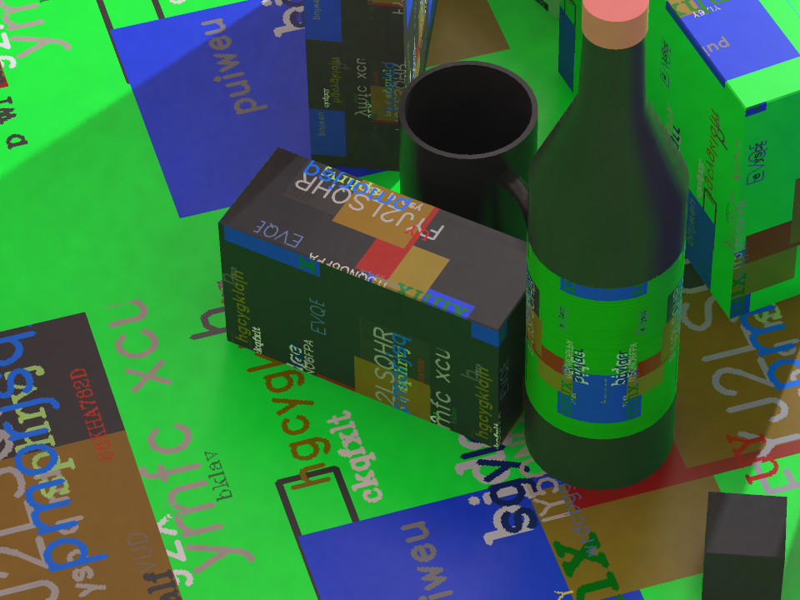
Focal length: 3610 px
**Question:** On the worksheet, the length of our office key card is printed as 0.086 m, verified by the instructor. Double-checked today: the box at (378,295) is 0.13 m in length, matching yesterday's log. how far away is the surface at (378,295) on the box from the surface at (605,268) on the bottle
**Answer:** I get 0.12 m.

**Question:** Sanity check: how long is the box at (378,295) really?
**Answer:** It's 0.13 m long.

